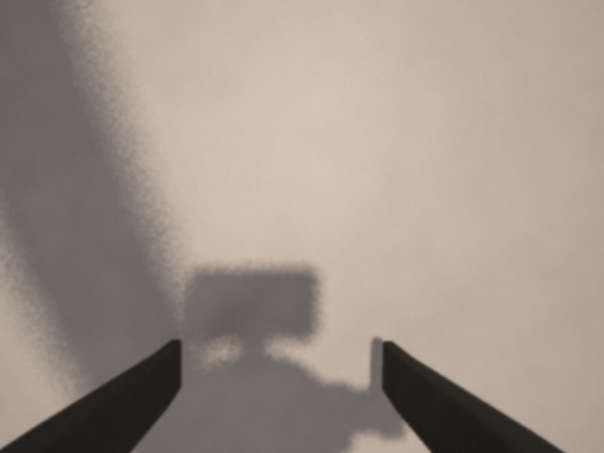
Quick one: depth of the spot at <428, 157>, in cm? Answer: 16.5
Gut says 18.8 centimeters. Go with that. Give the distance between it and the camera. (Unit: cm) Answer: 16.5
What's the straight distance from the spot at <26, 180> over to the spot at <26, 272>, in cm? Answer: 4.6
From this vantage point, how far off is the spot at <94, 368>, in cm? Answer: 16.6
